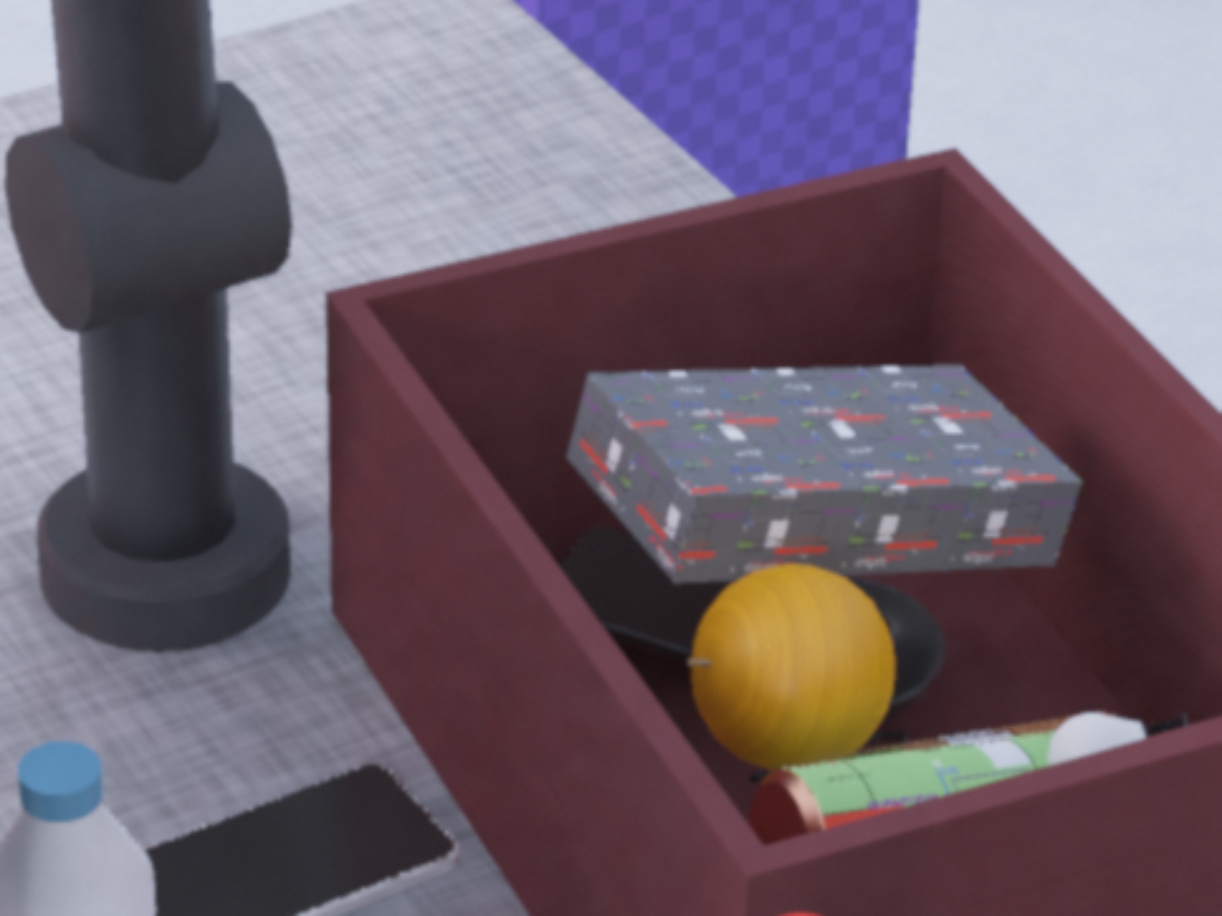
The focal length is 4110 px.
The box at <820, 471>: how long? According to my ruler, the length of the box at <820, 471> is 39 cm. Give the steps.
Real size = 39.0 cm (given)
No estimate is needed, so the answer is 39.0 cm.
